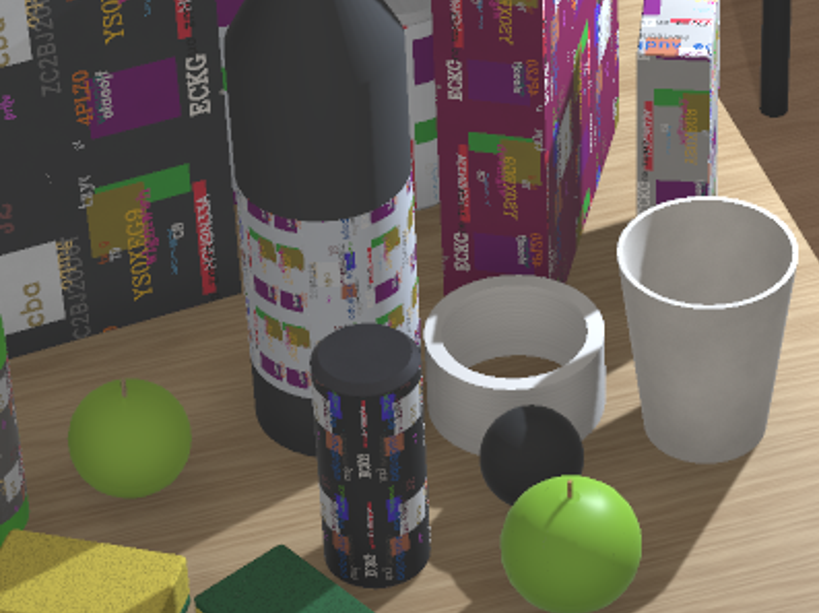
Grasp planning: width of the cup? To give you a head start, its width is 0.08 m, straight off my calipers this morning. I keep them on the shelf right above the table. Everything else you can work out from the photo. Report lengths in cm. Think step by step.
Actual span = 8.0 cm (given)
There's nothing to calculate: the width is 8.0 cm.
